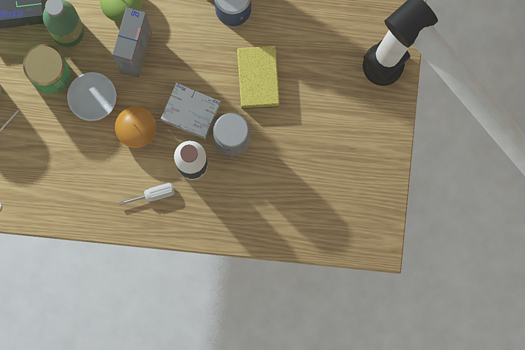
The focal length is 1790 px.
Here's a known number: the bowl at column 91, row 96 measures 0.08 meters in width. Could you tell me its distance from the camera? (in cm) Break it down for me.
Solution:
True size = 8.0 cm, as given
Edges: (67, 96), (116, 96)
Size in pixels = 116 − 67 = 49 px
Distance from the camera = focal length × true size ÷ size in pixels = 1790 × 8.0 ÷ 49 = 292.2 cm
